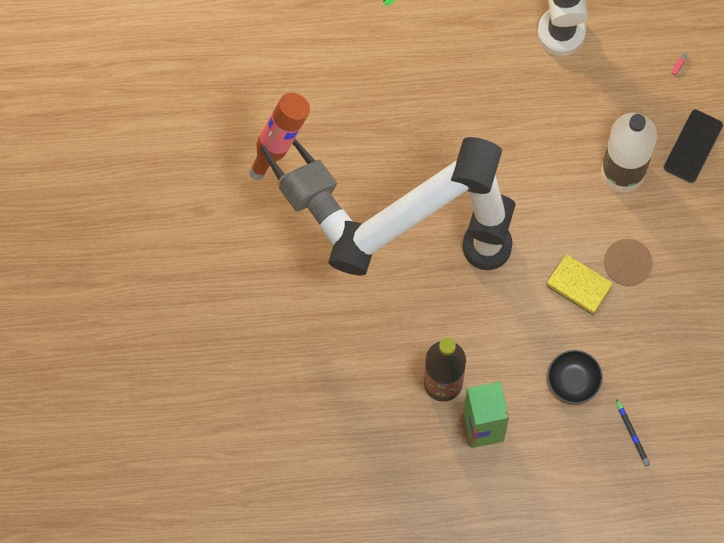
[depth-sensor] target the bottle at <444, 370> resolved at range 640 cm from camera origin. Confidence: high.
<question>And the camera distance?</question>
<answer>640 cm.</answer>
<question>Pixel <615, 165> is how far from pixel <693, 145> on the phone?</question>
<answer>29 cm.</answer>
